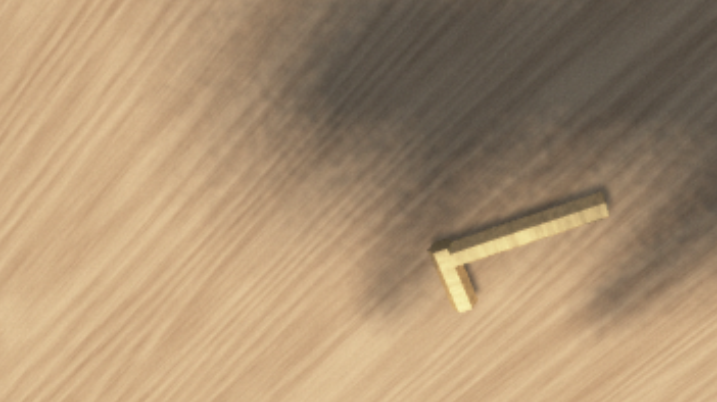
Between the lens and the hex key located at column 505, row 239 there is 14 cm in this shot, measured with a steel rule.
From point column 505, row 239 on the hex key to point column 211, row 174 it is 5.4 cm.
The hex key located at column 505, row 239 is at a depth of 14 cm.
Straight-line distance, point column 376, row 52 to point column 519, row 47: 2.4 cm.
